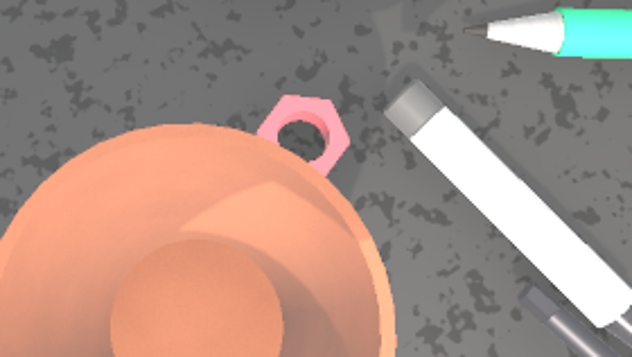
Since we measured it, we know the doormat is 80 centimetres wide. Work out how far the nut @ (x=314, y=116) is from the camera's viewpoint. Maybe 30.3 centimetres.
